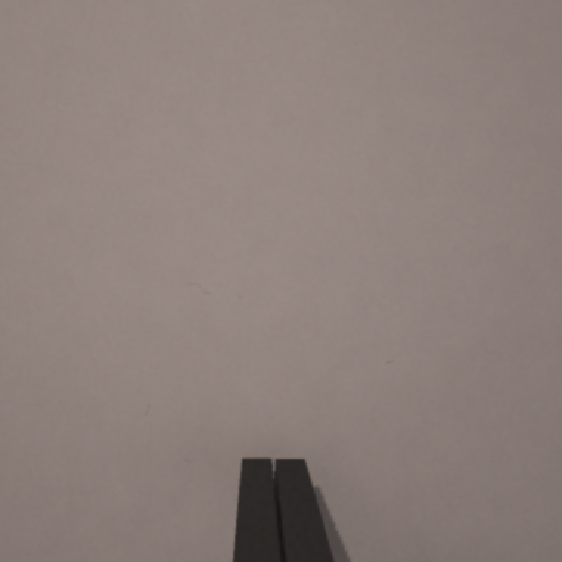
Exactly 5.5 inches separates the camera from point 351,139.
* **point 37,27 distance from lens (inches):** 6.3
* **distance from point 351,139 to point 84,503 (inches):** 5.4
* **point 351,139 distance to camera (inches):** 5.5
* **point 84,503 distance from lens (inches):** 5.9
